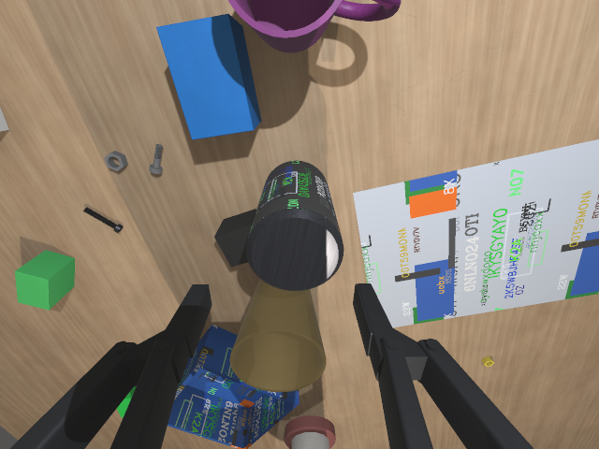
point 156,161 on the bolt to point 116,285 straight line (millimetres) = 185
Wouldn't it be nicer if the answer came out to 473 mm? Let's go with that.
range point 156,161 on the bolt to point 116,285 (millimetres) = 185
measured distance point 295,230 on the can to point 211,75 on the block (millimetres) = 126
